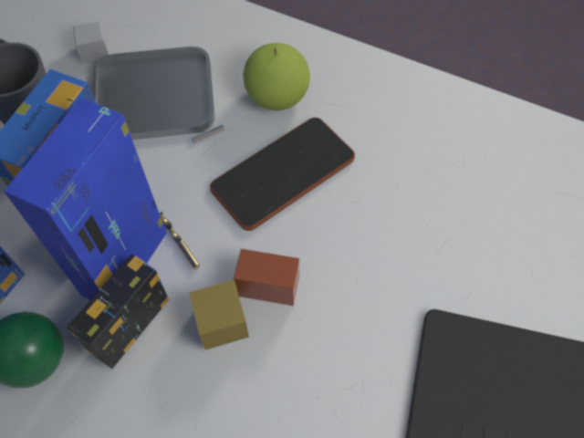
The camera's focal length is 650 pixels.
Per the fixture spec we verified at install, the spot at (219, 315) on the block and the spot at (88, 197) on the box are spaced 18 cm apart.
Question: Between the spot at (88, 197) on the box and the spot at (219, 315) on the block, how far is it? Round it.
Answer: 18 cm

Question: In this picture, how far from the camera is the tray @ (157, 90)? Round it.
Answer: 86 cm

